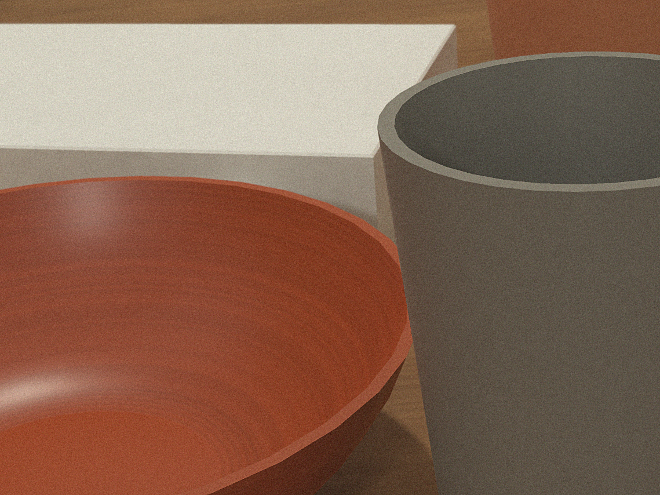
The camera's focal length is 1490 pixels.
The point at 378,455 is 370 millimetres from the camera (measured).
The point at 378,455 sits 370 millimetres from the camera.
